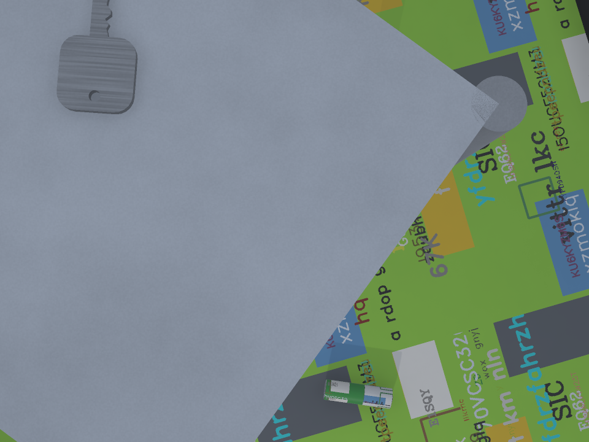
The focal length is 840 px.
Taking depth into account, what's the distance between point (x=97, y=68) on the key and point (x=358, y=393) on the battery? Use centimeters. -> 63.7 centimetres
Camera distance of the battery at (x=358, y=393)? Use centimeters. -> 86.9 centimetres
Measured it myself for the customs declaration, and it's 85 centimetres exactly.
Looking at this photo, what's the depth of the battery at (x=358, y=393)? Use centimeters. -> 85 centimetres
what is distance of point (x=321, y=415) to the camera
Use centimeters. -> 86.8 centimetres
